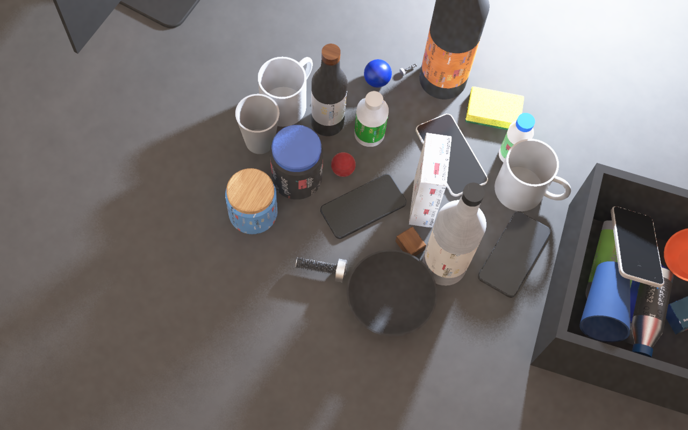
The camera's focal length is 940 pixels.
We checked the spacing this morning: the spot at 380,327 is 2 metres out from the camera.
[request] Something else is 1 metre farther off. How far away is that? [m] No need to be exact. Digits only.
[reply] 3
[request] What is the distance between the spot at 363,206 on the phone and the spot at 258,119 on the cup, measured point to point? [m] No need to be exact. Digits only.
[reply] 0.3
